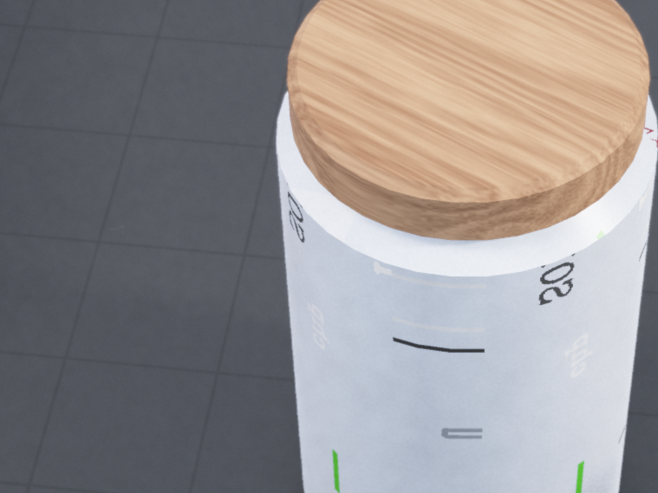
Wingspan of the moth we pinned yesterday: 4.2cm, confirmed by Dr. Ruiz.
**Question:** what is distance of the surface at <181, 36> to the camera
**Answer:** 65.7cm

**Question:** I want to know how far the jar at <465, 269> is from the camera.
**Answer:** 42.3cm

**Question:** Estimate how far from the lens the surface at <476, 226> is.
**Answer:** 41.6cm

